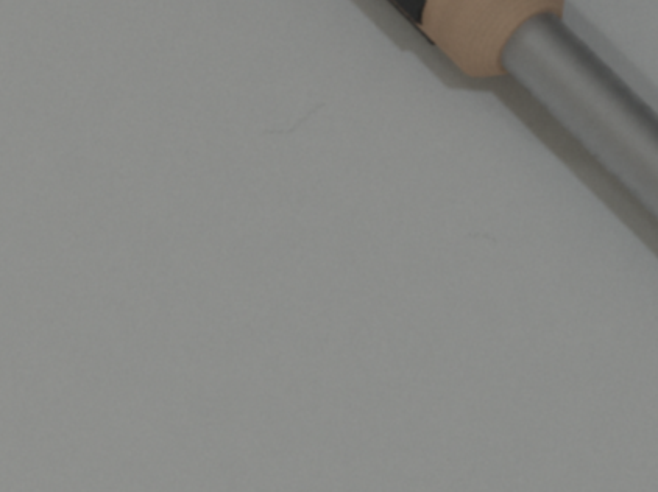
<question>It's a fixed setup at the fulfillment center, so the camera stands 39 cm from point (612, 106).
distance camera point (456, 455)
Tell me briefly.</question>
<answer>38.1 cm from the camera.</answer>
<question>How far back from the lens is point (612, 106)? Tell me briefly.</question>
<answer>Based on your figure, 39 cm.</answer>
